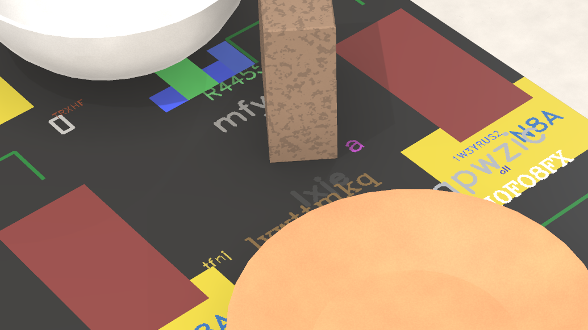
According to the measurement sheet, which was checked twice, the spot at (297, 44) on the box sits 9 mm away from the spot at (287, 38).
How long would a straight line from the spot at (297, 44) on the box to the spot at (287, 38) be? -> 9 mm
